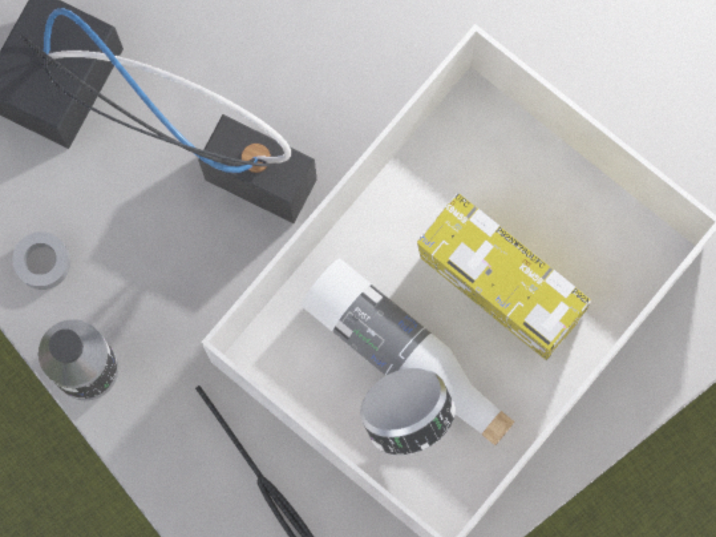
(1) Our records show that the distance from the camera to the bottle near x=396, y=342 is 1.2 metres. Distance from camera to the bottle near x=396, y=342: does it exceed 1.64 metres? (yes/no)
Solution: no
